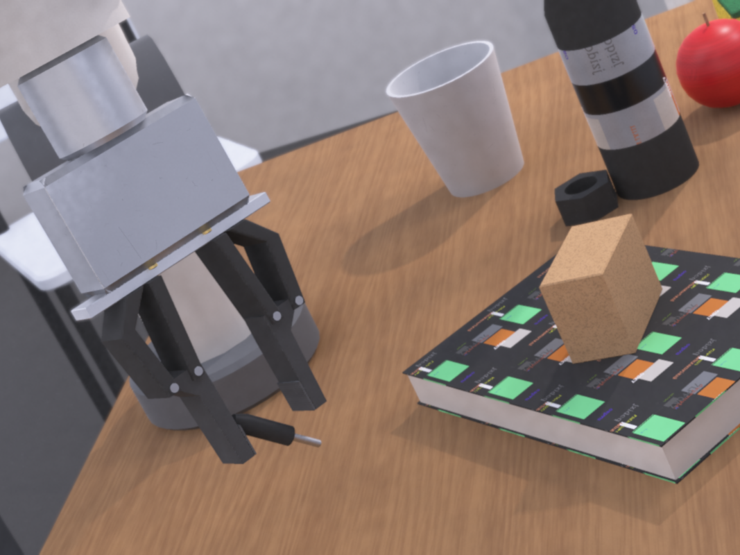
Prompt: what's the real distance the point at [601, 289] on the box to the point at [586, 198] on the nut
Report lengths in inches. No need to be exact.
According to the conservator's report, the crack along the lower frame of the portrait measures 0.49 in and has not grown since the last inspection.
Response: 10 in

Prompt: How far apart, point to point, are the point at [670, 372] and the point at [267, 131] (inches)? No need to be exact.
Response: 144 in

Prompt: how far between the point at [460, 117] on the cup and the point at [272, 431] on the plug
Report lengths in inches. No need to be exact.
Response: 18 in

